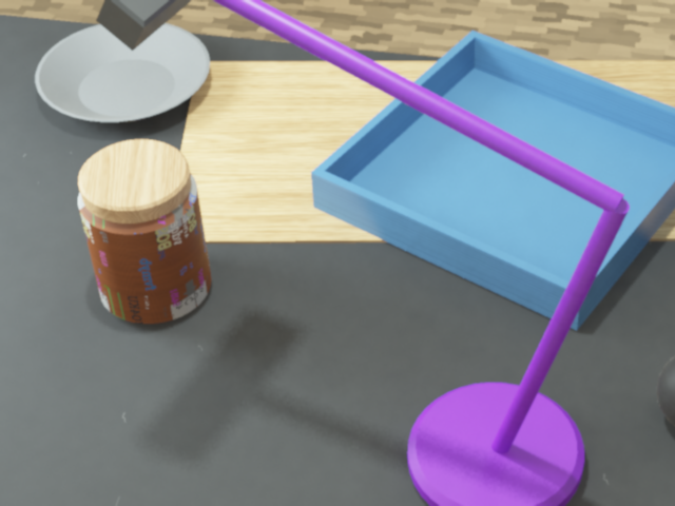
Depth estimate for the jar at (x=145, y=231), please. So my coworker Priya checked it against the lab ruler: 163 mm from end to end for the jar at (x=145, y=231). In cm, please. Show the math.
True size: about 16.3 cm (given)
Endpoints: (124, 141), (167, 320)
Size in pixels = sqrt((167 - 124)^2 + (320 - 141)^2) = 184 px
Focal length: about 1340 px
Distance from the camera = focal length * true size / size in pixels = 1340 * 16.3 / 184 = 118.7 cm
